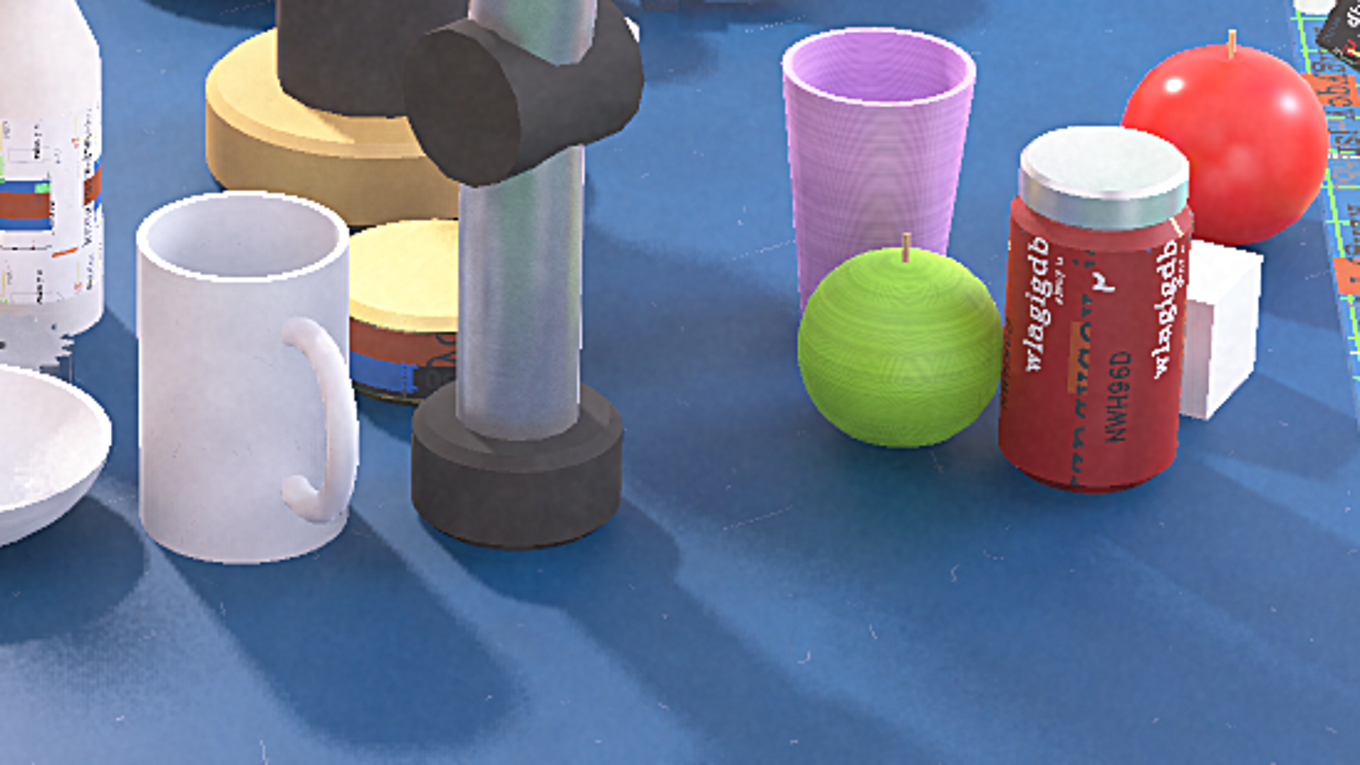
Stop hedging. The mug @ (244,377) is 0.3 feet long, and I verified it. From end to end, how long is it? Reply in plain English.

It's 0.3 feet long.

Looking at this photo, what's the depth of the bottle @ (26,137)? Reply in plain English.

The depth is 4.9 feet.

